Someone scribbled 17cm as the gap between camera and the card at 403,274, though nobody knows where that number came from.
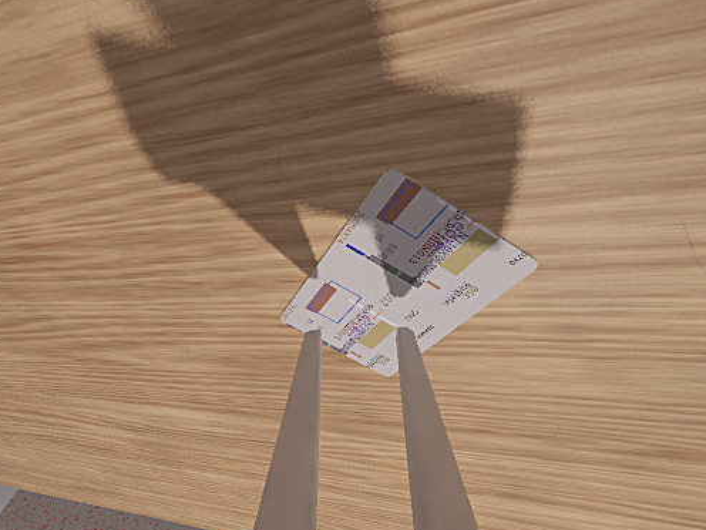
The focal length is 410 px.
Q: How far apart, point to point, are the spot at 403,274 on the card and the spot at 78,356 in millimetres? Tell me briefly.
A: Straight line: 211 mm.
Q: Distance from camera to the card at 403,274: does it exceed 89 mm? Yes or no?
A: yes
